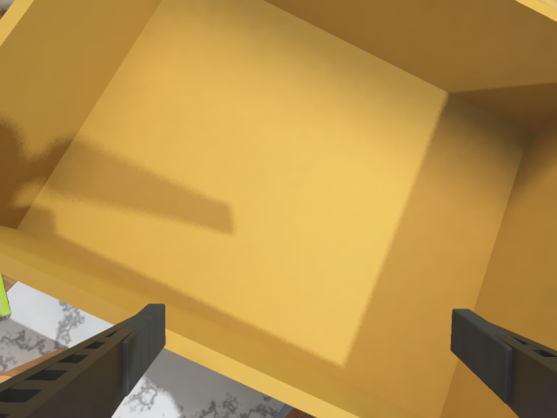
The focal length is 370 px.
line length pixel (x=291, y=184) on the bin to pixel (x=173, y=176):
78 mm
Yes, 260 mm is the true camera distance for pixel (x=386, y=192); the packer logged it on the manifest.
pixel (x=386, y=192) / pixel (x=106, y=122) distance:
198 mm
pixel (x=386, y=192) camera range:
260 mm
